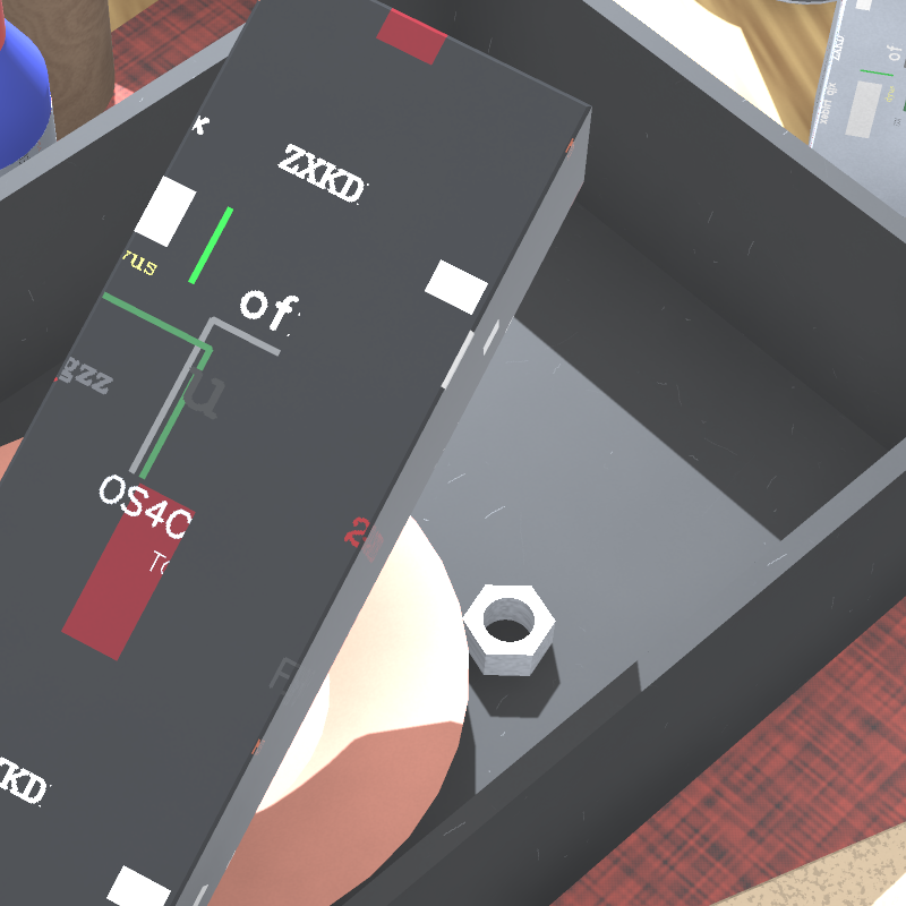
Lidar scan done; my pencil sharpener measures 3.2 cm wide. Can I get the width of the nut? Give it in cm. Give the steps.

Depth ≈ 60.6 cm
Edges: (464, 630), (553, 630)
Size in the image = 553 - 464 = 89 px
Focal length ≈ 2540 px
Real size = depth × size in the image / focal length = 60.6 × 89 / 2540 = 2.1 cm
